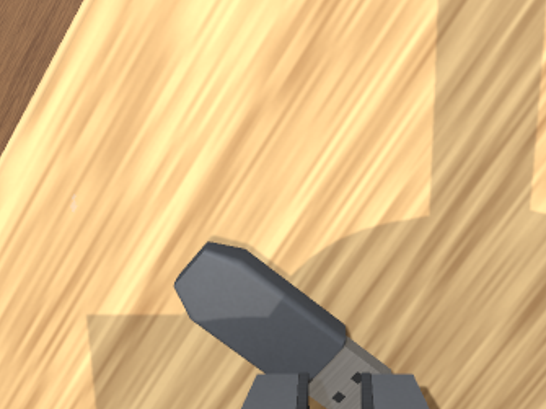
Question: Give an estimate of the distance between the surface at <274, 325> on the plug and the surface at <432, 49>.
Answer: ~5.4 centimetres

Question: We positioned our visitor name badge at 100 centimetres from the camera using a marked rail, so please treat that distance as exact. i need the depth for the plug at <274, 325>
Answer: The depth is 13.3 centimetres.

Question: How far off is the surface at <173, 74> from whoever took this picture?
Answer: 12.6 centimetres from the camera.

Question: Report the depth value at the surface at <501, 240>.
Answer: That's 13.2 centimetres.

